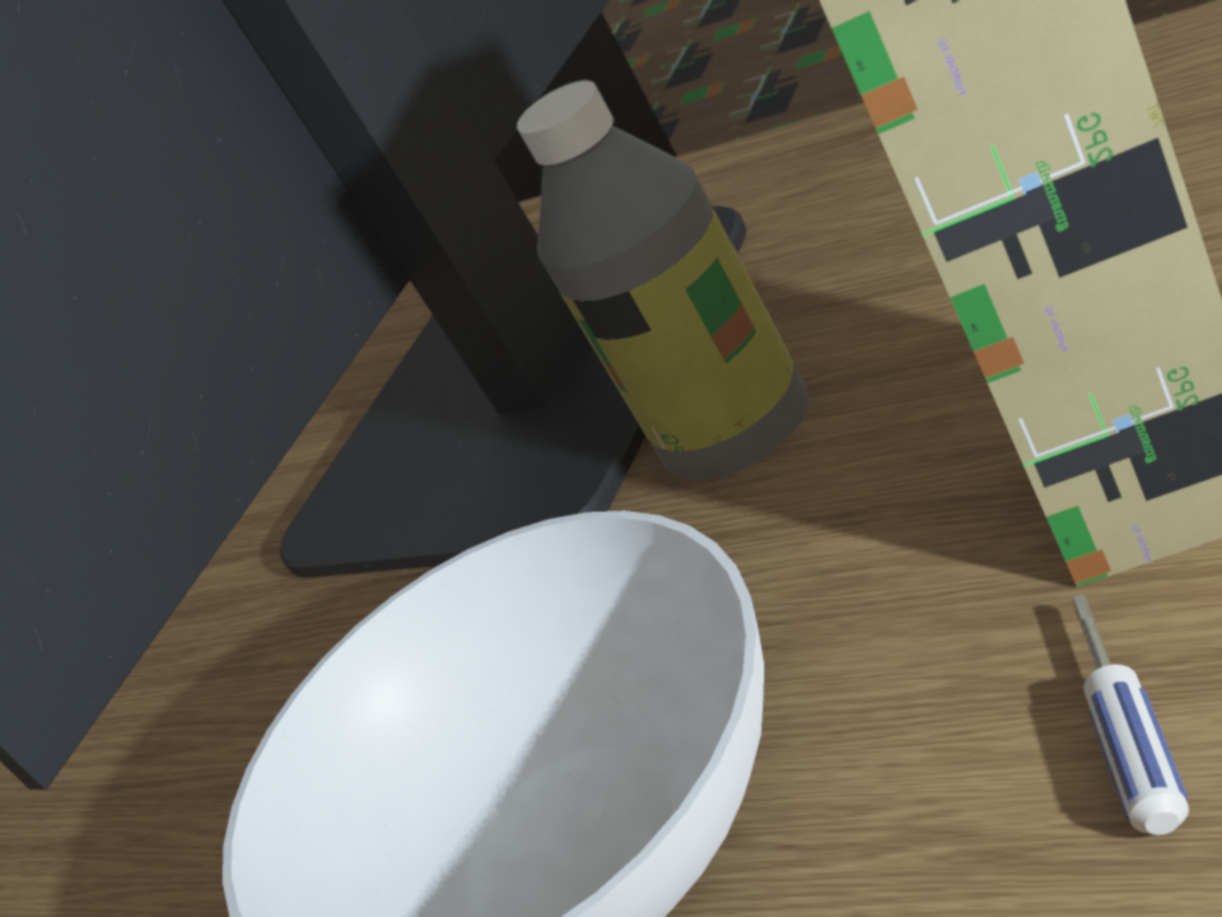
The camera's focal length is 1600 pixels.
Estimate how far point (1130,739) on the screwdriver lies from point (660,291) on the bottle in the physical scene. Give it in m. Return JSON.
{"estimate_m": 0.226}
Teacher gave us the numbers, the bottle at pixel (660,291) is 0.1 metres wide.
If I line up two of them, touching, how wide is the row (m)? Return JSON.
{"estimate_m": 0.2}
